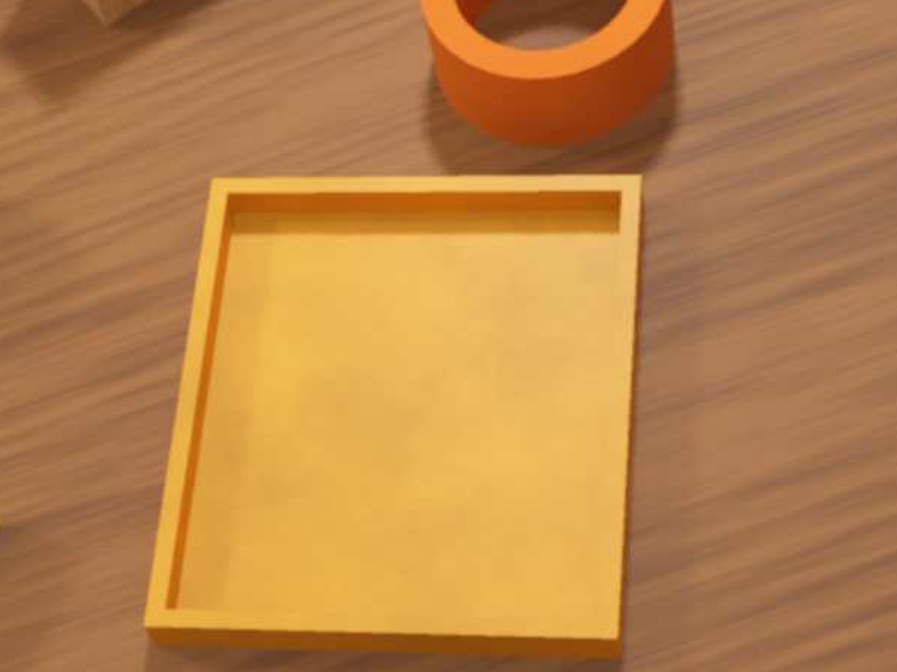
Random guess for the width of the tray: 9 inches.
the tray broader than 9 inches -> No
